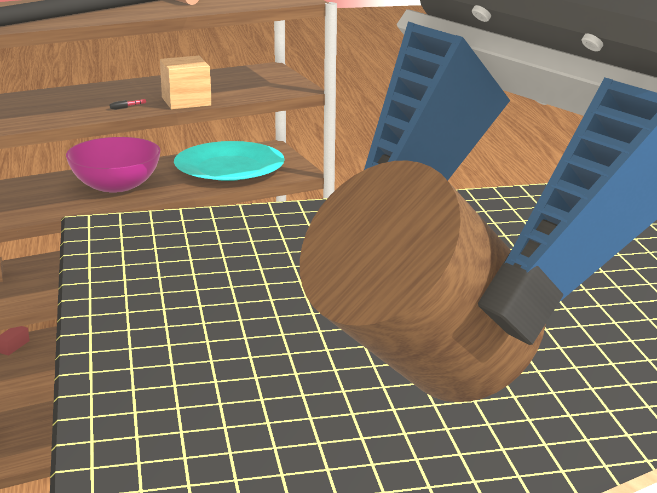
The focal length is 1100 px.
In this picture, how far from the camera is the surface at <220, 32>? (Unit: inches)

169.4 in

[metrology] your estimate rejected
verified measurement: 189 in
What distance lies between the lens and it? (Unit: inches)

189 in

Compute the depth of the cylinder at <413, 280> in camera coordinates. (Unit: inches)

10.6 in

